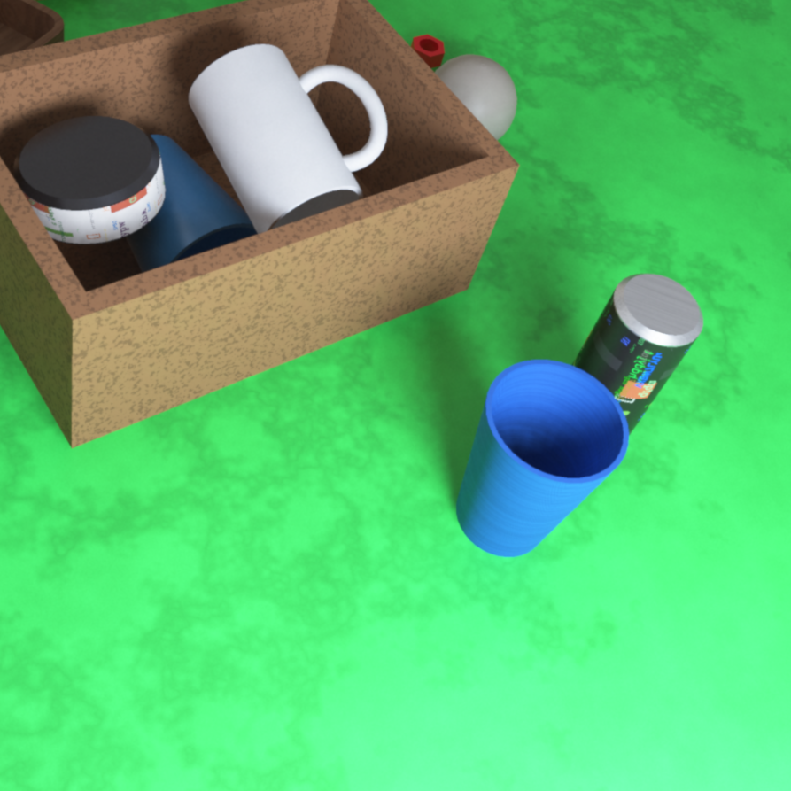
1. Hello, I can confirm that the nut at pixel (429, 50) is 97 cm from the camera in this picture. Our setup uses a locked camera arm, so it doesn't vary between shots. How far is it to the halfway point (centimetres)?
48.5 cm
